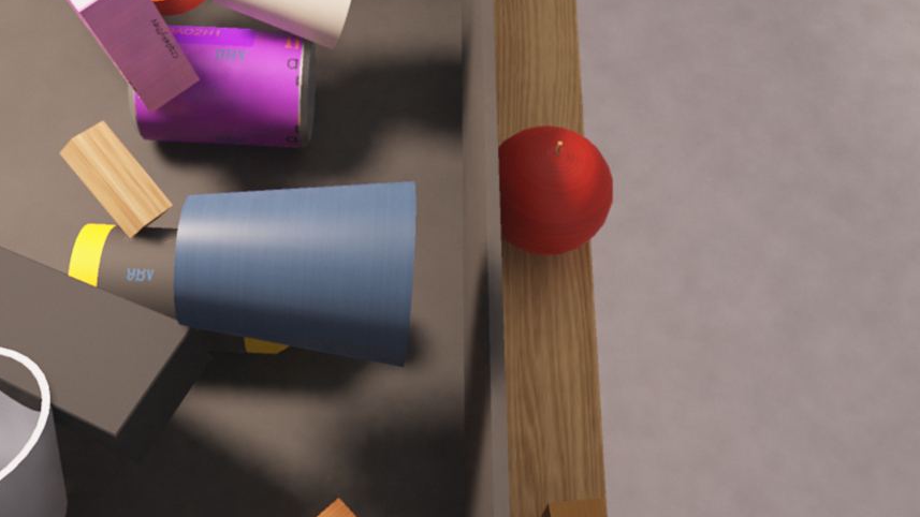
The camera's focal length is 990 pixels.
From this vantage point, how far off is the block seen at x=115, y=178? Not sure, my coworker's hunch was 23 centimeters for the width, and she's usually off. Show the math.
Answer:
True size ≈ 2.9 cm
Endpoints: (94, 195), (136, 161)
Size in the image = √((136 - 94)² + (195 - 161)²) = 54 px
Depth = focal length · true size / size in the image = 990 · 2.9 / 54 = 53.2 cm
